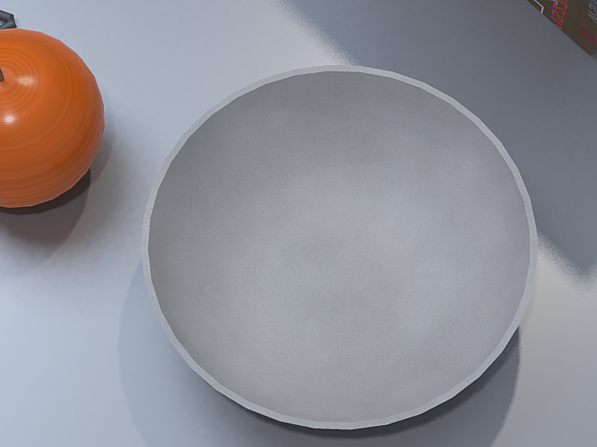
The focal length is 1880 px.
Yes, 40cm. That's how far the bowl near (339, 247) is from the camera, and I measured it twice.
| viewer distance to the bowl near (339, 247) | 40cm |
